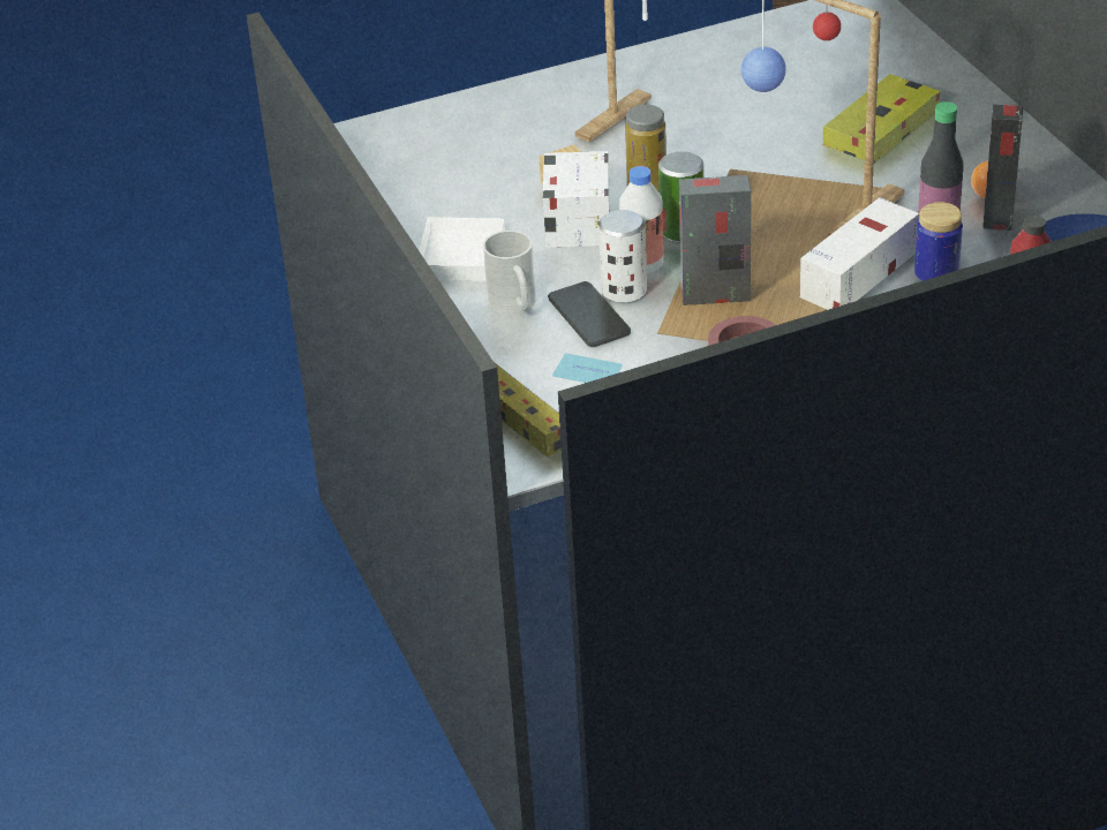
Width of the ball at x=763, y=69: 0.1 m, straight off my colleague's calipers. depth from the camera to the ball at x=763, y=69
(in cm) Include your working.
Actual span ~ 10.0 cm (your figure)
Edge pixels: (742, 69), (785, 69)
Span in pixels = 785 - 742 = 43 px
Focal length ~ 2260 px
Depth = focal length * actual span / span in pixels = 2260 * 10.0 / 43 = 525.6 cm
